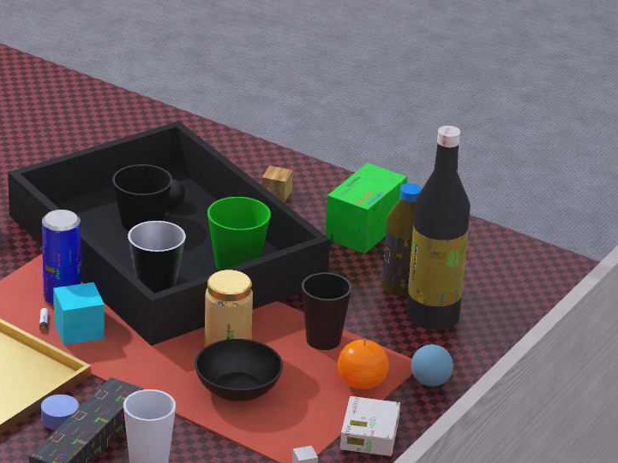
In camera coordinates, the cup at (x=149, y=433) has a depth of 2.83 m.
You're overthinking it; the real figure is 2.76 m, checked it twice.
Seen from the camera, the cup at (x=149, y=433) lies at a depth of 2.76 m.
